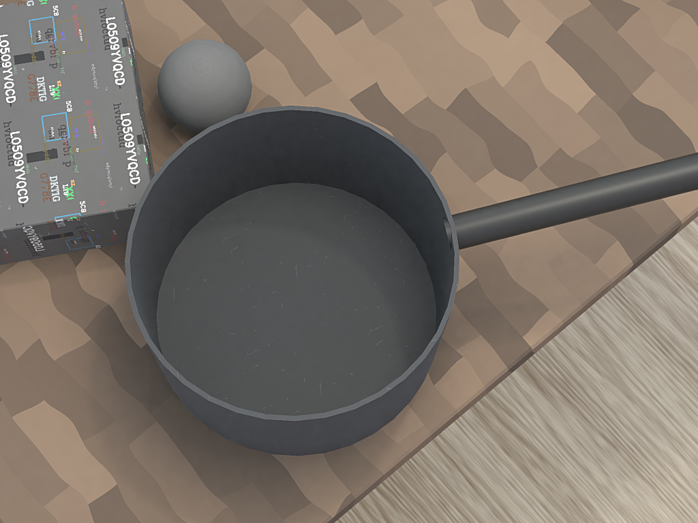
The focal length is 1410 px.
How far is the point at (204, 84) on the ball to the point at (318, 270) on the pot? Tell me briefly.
About 5.8 inches apart.

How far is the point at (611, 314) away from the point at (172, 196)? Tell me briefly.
Estimated: 38.2 inches.

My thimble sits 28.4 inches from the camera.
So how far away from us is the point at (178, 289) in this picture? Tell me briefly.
About 37.5 inches.

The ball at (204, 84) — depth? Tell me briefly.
About 37 inches from the camera.

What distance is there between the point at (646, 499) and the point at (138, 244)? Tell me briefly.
Around 39.2 inches.

